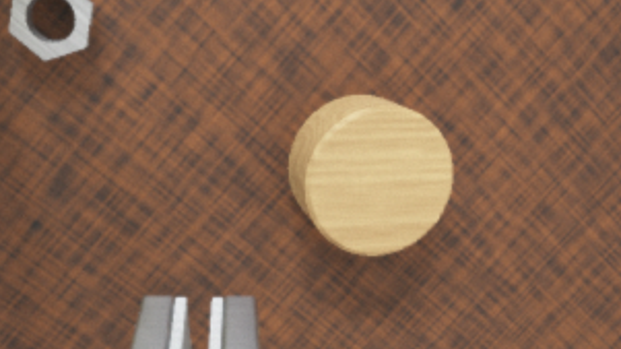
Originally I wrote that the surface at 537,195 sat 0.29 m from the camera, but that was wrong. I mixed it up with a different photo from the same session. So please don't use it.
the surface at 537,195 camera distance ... 0.23 m.
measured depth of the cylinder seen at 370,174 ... 0.19 m.
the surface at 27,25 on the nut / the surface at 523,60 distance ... 0.15 m.
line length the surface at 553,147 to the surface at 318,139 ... 0.09 m.
